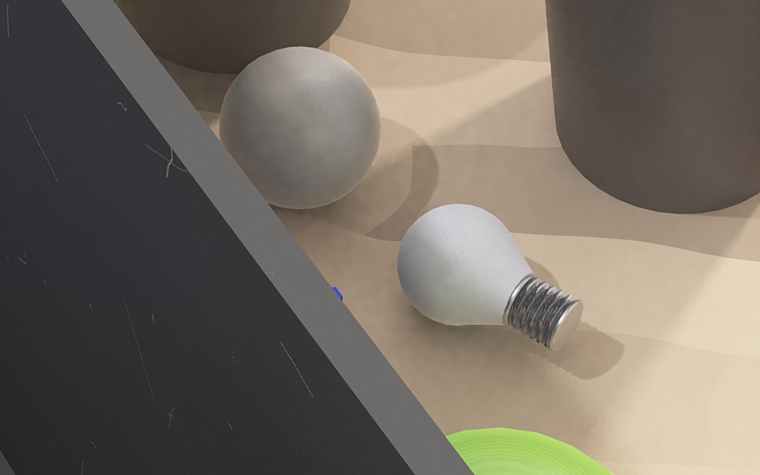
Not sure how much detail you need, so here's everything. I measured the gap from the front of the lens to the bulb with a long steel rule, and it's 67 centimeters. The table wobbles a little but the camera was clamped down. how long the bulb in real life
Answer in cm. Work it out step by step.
Depth ~ 67.0 cm (as stated)
Edges: (415, 221), (534, 339)
Span in pixels = sqrt((534 - 415)**2 + (339 - 221)**2) = 168 px
Focal length ~ 2440 px
Real span = depth * span in pixels / focal length = 67.0 * 168 / 2440 = 4.6 cm
